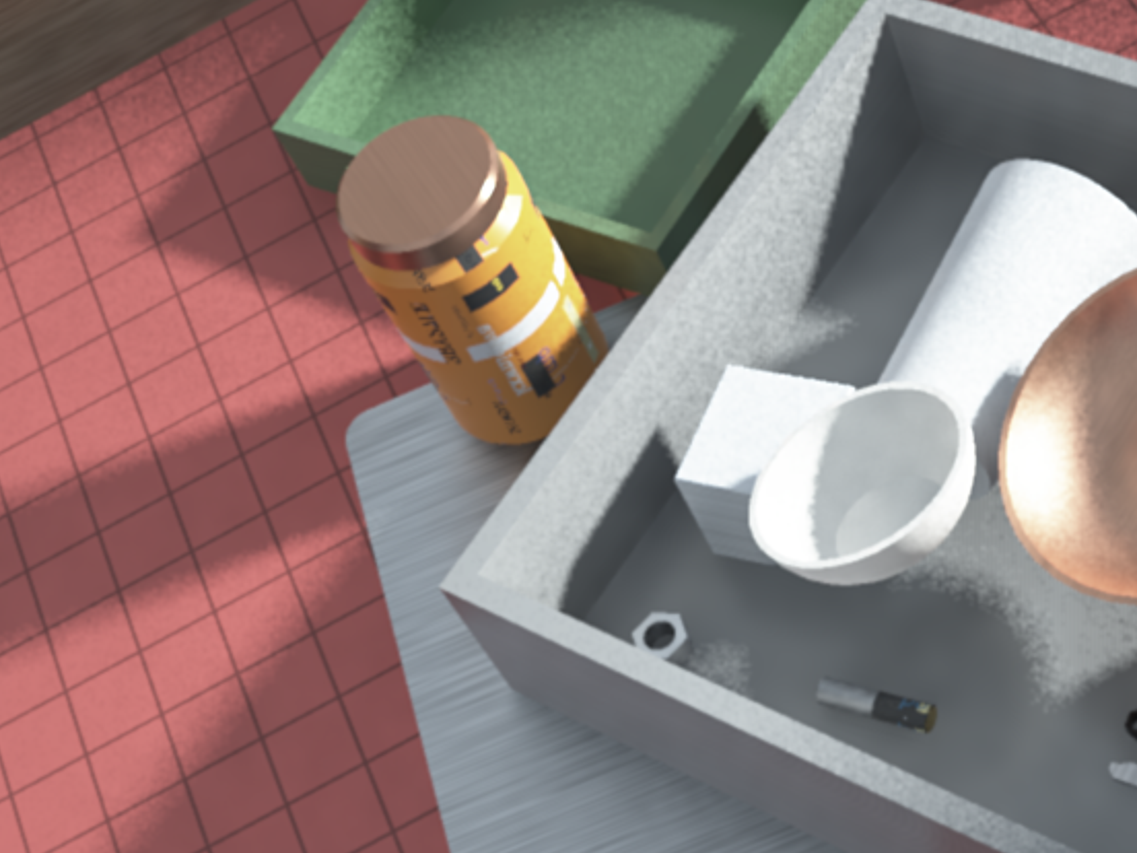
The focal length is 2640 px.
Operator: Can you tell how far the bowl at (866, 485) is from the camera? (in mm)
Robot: I'd say 943 millimetres.
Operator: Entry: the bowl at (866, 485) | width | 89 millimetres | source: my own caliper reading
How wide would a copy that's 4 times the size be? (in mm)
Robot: Going by the figure you gave, it's 356 millimetres.
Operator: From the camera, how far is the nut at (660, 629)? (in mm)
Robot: It's 1082 millimetres away.
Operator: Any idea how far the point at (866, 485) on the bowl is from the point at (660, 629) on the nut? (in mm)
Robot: I get 112 millimetres.
